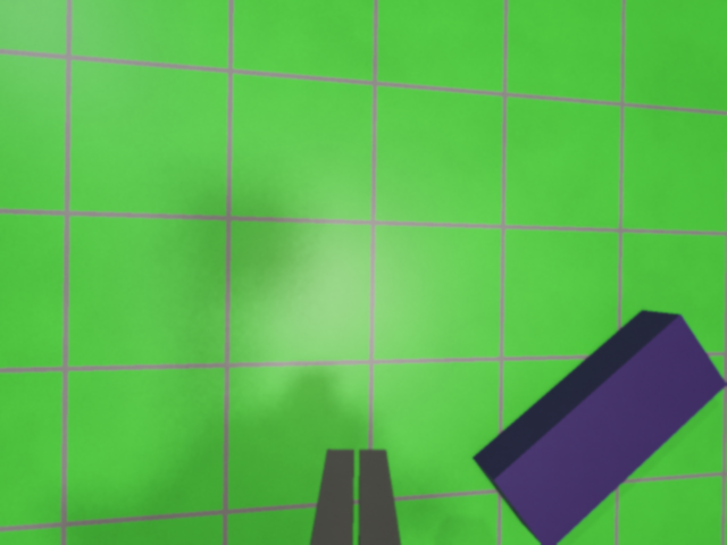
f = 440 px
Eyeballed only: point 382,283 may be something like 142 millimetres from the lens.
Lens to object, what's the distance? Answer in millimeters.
163 millimetres
